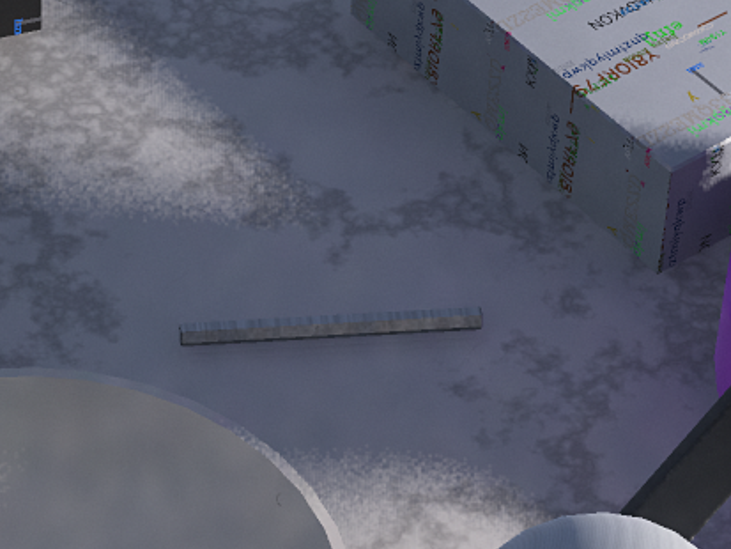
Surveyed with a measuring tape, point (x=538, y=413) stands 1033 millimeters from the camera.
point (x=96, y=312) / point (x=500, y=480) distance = 118 millimeters.
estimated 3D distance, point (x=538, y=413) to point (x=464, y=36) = 121 millimeters.
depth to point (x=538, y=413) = 1033 millimeters.
